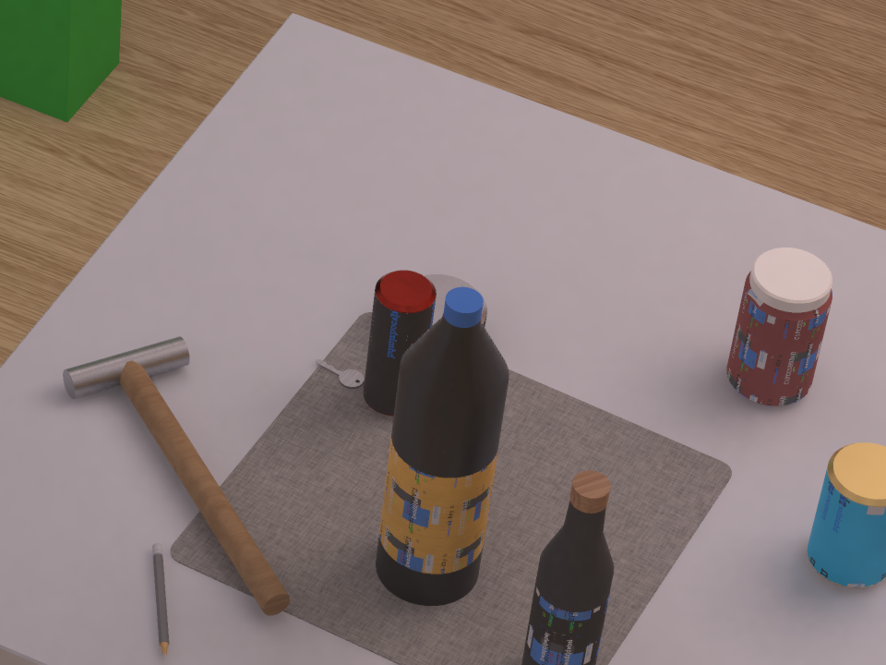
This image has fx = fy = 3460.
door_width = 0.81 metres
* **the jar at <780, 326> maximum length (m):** 0.14
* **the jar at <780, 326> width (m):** 0.08
